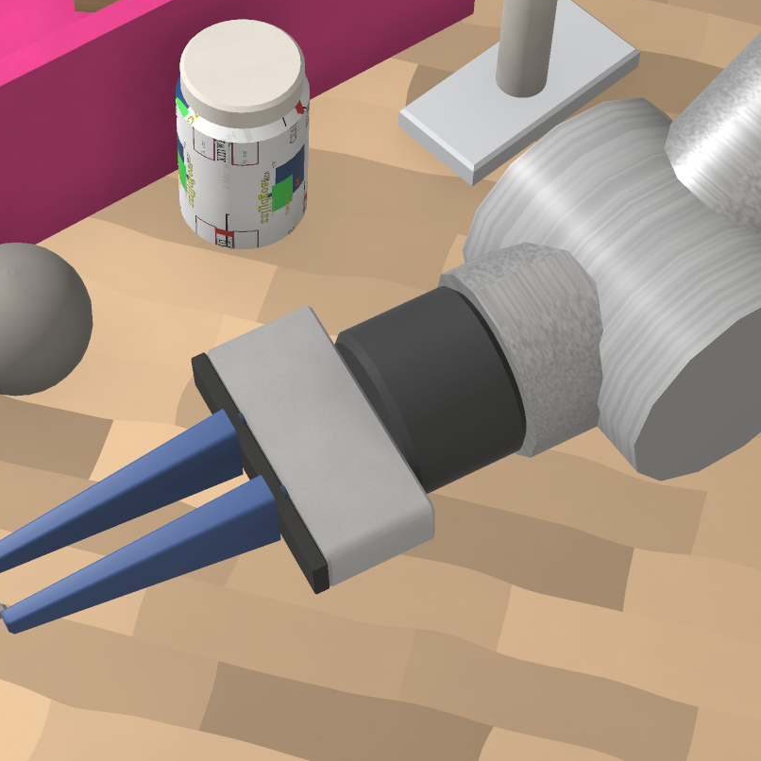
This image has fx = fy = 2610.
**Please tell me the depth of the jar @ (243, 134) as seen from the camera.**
1.182 meters

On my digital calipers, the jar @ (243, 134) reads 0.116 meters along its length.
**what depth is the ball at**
1.192 meters

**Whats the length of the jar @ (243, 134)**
0.116 meters

